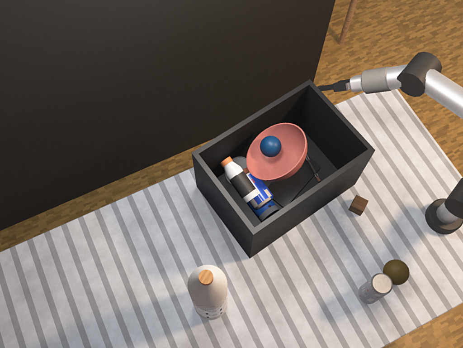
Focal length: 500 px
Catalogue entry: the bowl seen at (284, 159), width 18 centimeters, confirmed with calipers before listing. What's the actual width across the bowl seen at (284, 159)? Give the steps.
Actual span = 18.0 cm (your figure)
Answer: 18.0 cm
